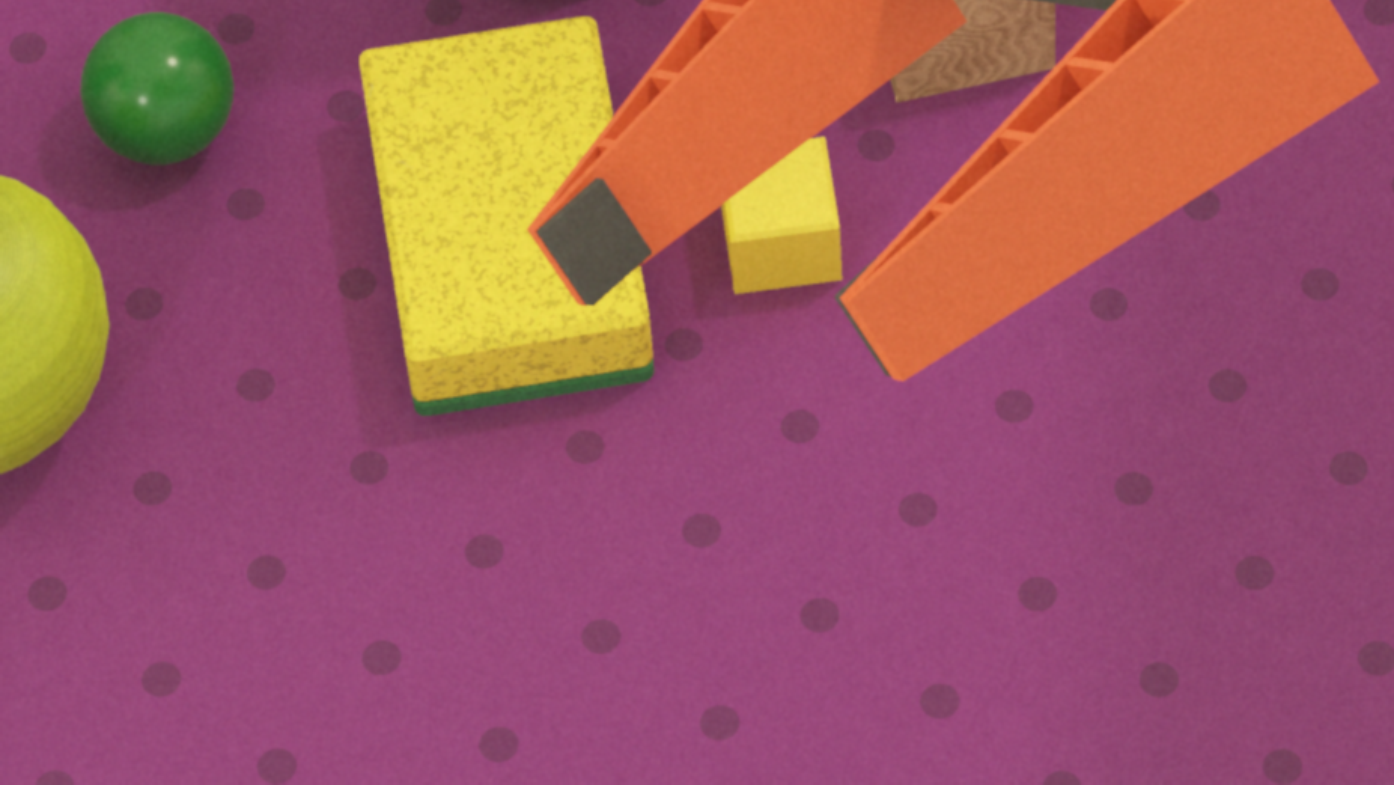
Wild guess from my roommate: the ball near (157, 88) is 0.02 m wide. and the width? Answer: 0.04 m
